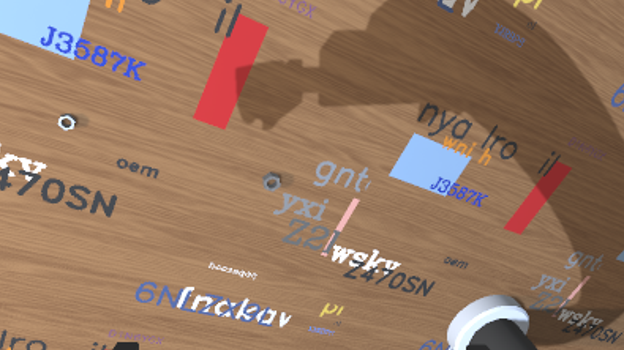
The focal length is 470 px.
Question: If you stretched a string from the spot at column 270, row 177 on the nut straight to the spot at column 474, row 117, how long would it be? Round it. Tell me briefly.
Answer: They're about 18cm apart.

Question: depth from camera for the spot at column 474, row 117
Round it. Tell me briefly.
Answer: Its depth is about 41cm.

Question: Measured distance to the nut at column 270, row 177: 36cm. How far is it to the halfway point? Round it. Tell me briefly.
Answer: It works out to 18cm.

